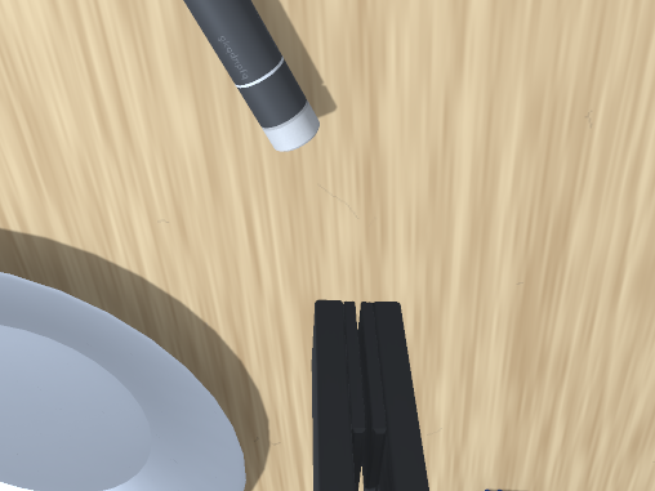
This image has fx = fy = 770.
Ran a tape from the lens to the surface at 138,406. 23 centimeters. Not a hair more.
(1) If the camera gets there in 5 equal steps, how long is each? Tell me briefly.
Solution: That would be 4.6 centimeters.
